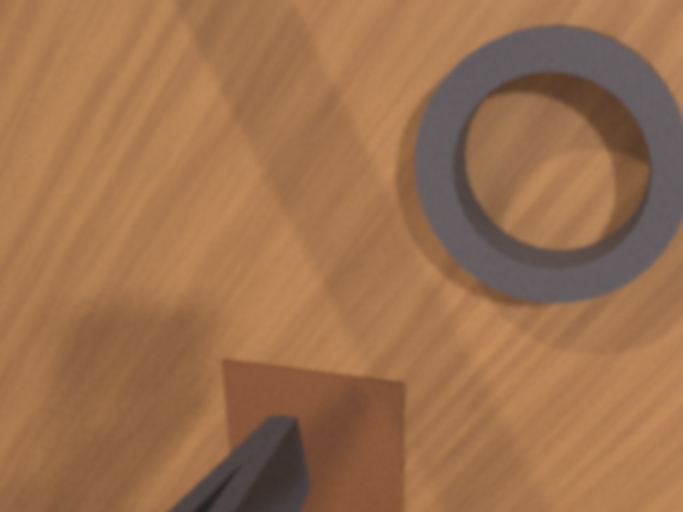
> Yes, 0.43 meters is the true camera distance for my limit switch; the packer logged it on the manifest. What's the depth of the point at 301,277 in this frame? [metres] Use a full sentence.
The point at 301,277 is at a depth of 0.356 meters.
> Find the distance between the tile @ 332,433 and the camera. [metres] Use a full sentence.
The tile @ 332,433 is at a depth of 0.377 meters.
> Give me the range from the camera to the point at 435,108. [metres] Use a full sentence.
The point at 435,108 is at a depth of 0.283 meters.
